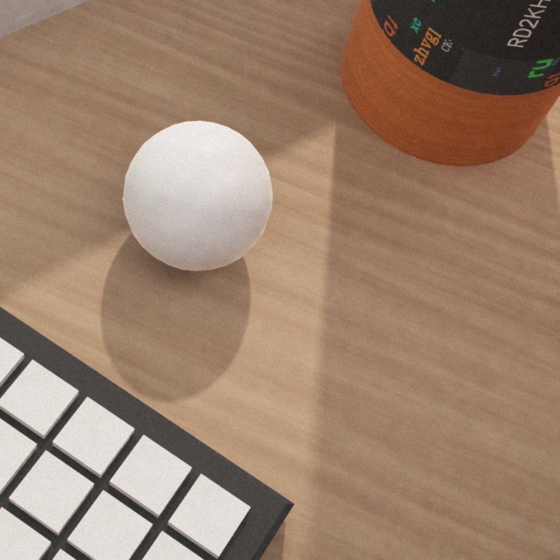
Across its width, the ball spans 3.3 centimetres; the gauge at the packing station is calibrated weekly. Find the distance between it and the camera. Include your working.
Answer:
True size ≈ 3.3 cm (given)
Edges: (123, 196), (272, 196)
Size in the image = 272 - 123 = 149 px
Focal length ≈ 1040 px
Depth = focal length · true size / size in the image = 1040 · 3.3 / 149 = 23.0 cm
